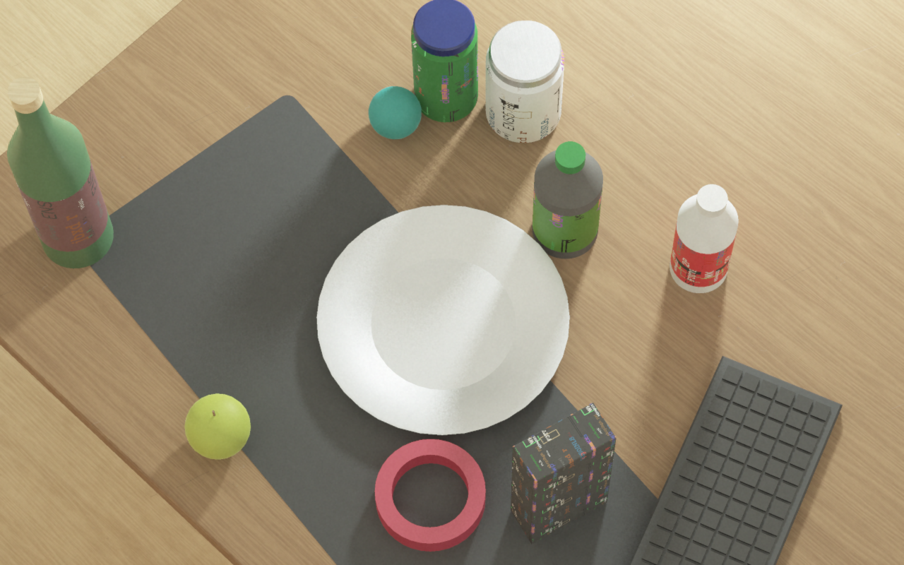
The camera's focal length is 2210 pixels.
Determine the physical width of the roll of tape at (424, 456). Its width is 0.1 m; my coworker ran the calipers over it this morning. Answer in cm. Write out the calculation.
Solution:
True size = 10.0 cm, as given
No estimate is needed, so the answer is 10.0 cm.
